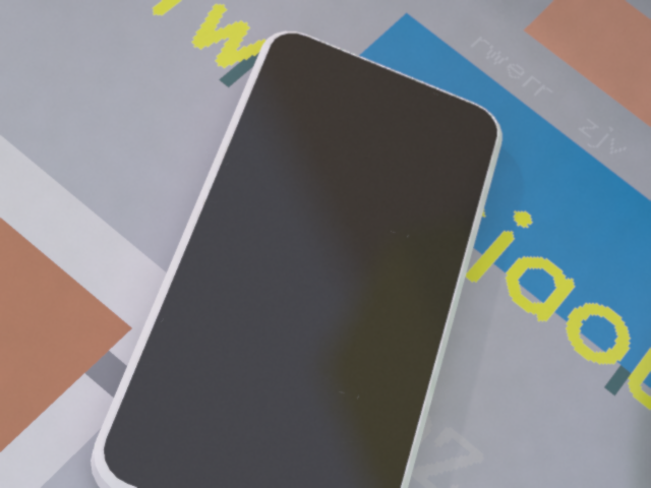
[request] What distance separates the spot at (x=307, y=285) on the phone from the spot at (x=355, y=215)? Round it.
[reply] 0.03 m
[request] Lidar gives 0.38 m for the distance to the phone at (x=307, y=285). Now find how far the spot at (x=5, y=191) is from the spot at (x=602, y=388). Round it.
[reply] 0.17 m
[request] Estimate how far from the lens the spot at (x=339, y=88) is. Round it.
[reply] 0.42 m
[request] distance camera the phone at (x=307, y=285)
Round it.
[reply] 0.38 m
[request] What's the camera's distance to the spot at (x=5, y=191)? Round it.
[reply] 0.38 m
